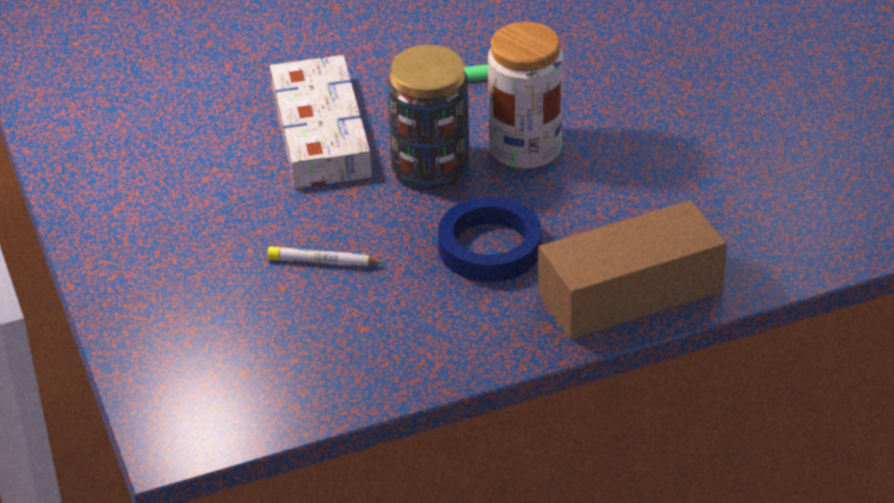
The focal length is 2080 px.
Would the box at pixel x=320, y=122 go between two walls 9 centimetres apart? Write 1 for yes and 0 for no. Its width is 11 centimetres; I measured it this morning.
0

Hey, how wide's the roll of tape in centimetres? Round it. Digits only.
13

